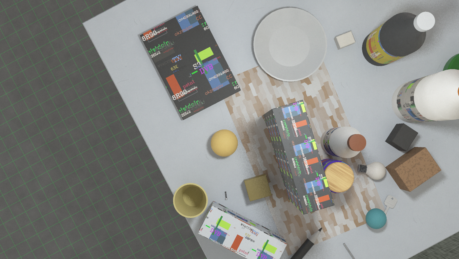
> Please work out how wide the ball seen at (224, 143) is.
5.5 centimeters
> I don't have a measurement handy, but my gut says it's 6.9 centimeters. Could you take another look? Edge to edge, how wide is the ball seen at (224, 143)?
5.5 centimeters
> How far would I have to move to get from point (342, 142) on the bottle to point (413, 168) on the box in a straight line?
19.9 centimeters
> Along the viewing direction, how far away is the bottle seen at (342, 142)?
110.2 centimeters
